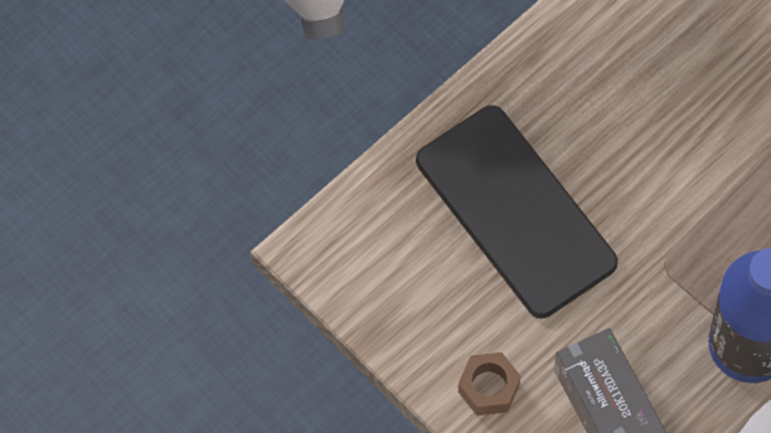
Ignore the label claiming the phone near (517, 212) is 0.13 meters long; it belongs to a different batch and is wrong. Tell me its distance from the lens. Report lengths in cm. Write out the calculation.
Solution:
Physical size ≈ 15.8 cm
Edge pixels: (452, 127), (581, 295)
Apparent size = √((581 - 452)² + (295 - 127)²) = 212 px
Focal length ≈ 3390 px
Depth = focal length × physical size / apparent size = 3390 × 15.8 / 212 = 252.7 cm
